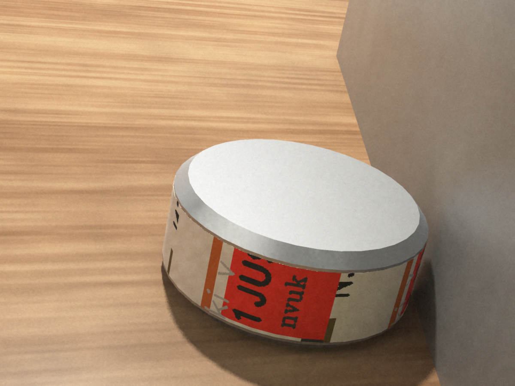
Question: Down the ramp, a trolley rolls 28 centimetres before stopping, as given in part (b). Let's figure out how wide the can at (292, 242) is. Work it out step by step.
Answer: Depth ~ 30.0 cm
Edge pixels: (169, 213), (416, 275)
Apparent size = sqrt((416 - 169)**2 + (275 - 213)**2) = 255 px
Focal length ~ 940 px
True size = depth * apparent size / focal length = 30.0 * 255 / 940 = 8.1 cm
